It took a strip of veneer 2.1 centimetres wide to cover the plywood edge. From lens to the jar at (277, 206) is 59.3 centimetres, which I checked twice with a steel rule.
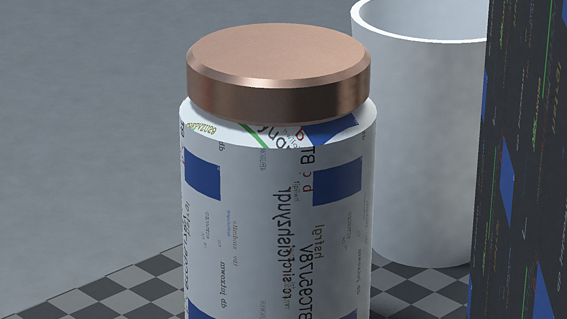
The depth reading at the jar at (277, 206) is 59.3 centimetres.
